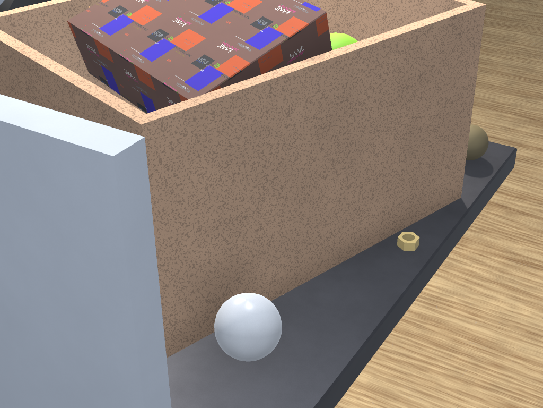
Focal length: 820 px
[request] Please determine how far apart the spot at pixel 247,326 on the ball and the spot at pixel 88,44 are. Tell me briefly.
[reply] Approximately 30.6 centimeters.
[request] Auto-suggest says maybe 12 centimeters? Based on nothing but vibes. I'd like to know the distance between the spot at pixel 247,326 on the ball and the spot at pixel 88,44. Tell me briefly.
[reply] About 30.6 centimeters apart.
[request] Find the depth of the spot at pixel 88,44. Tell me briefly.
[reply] Maybe 76.5 centimeters.
